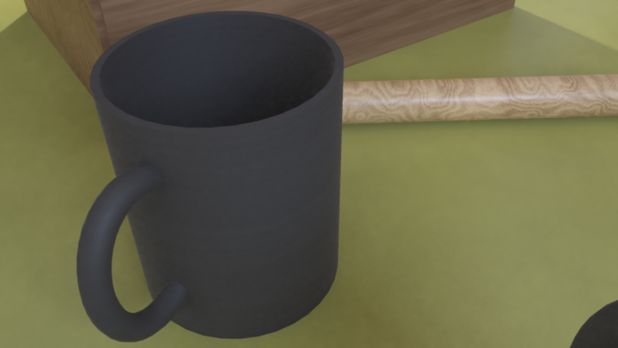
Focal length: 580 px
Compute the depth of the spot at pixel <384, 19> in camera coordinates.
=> ~400mm.
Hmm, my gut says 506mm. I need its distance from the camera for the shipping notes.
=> ~400mm.
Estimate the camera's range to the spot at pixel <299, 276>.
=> ~221mm.
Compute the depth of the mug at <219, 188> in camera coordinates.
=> ~181mm.
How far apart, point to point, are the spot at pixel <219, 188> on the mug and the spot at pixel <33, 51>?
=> ~317mm.
